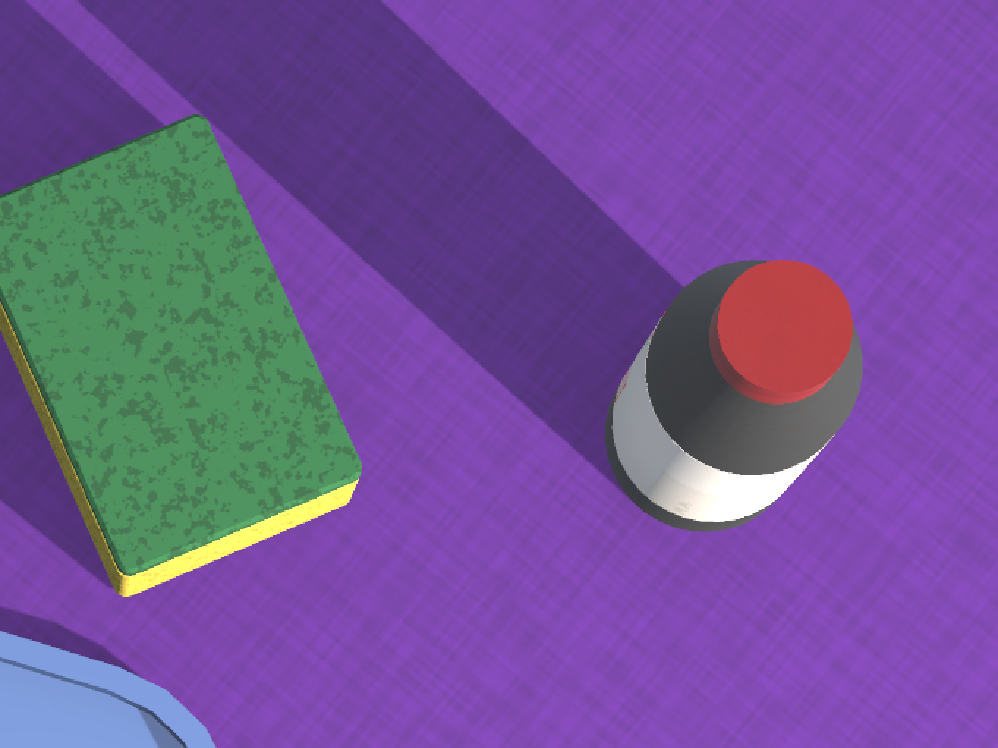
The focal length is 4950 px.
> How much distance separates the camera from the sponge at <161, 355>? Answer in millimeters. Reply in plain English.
About 1184 millimetres from the camera.
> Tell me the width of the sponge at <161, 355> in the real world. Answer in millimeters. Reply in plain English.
It measures about 66 millimetres.
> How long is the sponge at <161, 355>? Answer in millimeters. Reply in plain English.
About 101 millimetres.
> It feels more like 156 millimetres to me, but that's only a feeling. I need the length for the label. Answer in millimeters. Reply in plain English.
close to 101 millimetres
